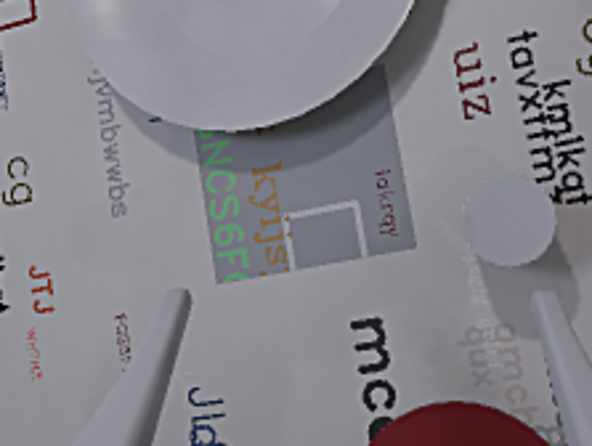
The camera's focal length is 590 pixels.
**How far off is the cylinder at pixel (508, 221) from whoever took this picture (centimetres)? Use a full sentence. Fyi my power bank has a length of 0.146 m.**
The distance from the camera to the cylinder at pixel (508, 221) is 20.7cm.

